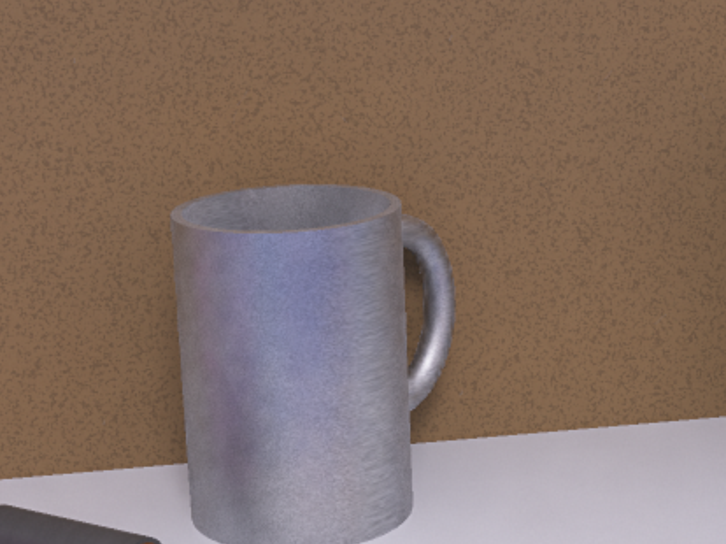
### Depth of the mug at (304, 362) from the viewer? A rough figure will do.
19 inches.

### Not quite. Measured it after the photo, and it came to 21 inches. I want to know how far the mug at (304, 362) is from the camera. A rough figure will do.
21 inches.

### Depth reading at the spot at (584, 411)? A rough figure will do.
25 inches.

